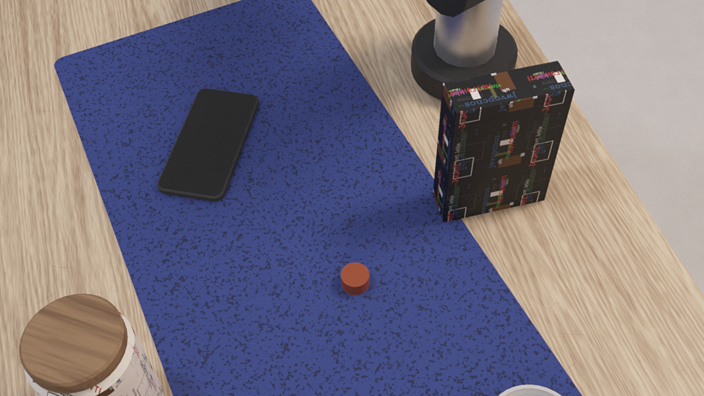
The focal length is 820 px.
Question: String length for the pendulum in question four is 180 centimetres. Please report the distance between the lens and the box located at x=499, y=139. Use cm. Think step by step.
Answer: True span ≈ 11.3 cm
Endpoints: (436, 154), (563, 129)
Span in pixels = sqrt((563 - 436)^2 + (154 - 129)^2) = 129 px
Depth = focal length * true span / span in pixels = 820 * 11.3 / 129 = 71.8 cm
